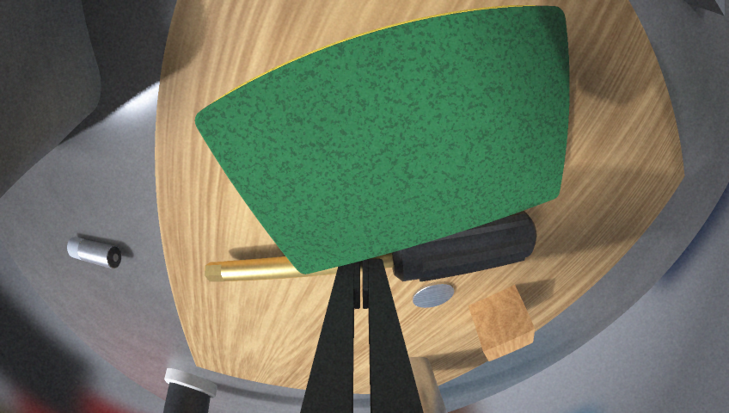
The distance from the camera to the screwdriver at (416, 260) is 9.1 centimeters.
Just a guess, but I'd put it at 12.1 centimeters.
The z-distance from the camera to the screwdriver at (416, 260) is 9.1 centimeters.
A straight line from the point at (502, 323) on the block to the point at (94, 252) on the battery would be 25.4 centimeters long.
